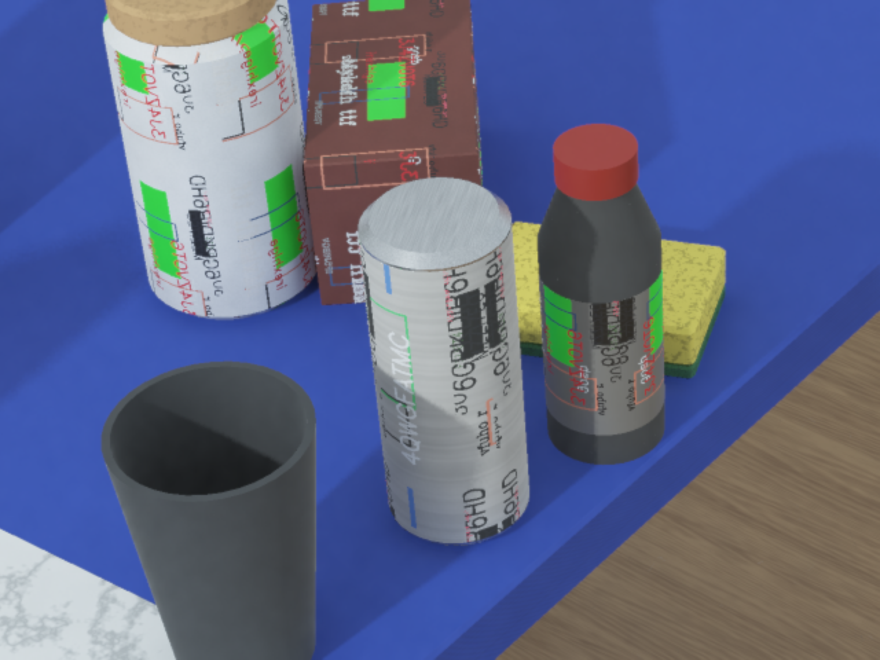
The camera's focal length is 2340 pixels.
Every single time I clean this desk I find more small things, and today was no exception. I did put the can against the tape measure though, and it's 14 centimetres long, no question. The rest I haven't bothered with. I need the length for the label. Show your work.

Real size ≈ 14.0 cm (given)
No estimate is needed, so the answer is 14.0 cm.
